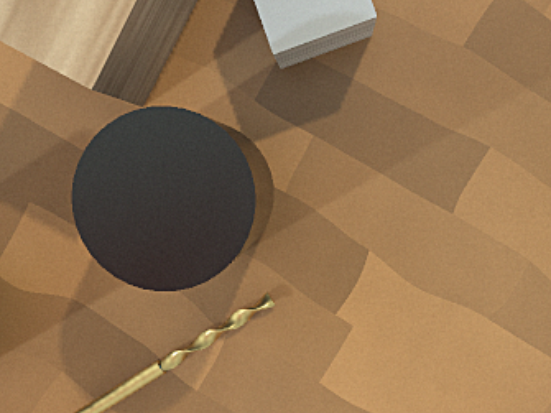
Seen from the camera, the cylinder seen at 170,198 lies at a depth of 16.5 centimeters.
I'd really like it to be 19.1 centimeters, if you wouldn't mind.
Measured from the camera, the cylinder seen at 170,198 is 16.5 centimeters away.
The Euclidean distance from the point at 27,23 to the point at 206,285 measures 8.3 centimeters.
